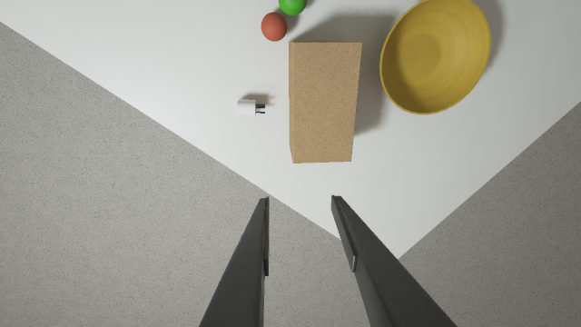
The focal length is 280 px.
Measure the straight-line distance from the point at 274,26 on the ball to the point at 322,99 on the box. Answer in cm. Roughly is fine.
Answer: 12
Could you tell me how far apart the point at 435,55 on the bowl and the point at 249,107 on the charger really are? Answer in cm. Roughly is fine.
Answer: 32
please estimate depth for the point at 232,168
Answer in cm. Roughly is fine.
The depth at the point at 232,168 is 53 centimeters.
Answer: 53
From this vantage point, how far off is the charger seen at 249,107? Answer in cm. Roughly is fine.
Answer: 45
